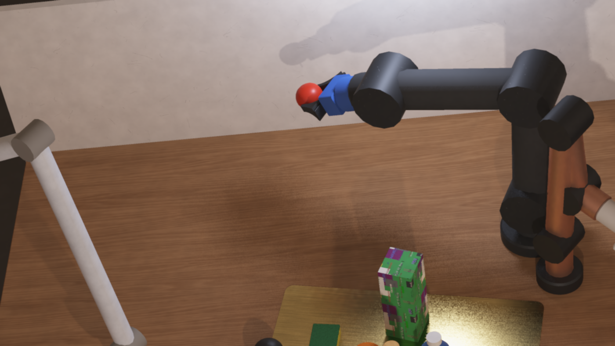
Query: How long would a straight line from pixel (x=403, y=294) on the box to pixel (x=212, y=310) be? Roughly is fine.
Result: 46 cm
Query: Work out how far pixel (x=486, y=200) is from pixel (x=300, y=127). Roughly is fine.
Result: 51 cm
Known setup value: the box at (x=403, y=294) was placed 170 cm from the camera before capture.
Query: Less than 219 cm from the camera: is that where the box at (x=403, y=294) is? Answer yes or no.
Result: yes
